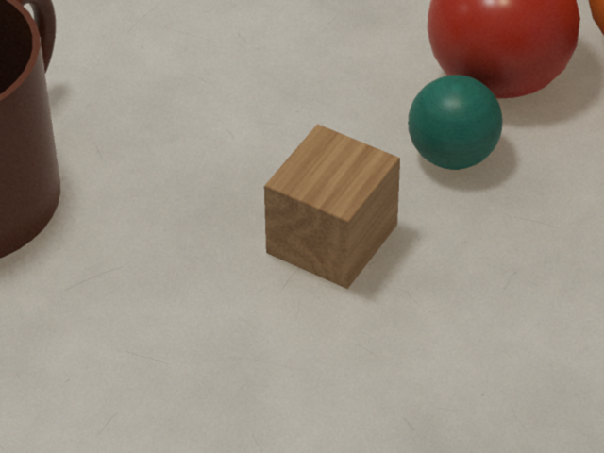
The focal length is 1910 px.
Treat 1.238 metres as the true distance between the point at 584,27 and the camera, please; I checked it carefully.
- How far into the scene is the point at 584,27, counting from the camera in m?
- Depth: 1.238 metres.
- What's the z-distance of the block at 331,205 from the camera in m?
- 1.052 metres from the camera.
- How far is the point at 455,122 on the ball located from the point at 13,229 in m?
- 0.263 metres
